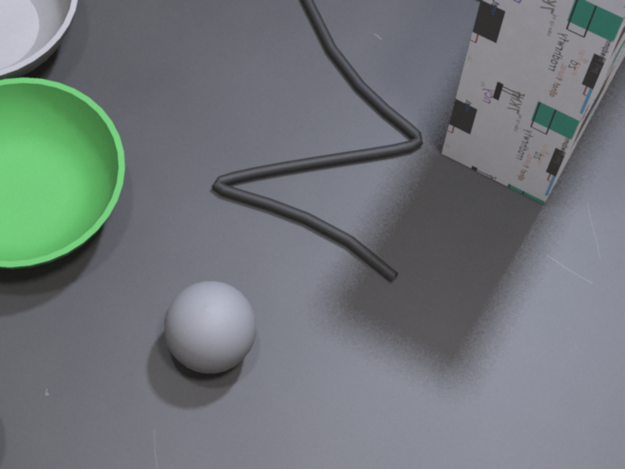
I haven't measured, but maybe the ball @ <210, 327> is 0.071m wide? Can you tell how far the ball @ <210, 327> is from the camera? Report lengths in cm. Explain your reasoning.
Real span ≈ 4.2 cm
Opposite edges: (164, 327), (256, 327)
Apparent span = 256 − 164 = 92 px
Focal length ≈ 1340 px
Depth = focal length × real span / apparent span = 1340 × 4.2 / 92 = 61.2 cm
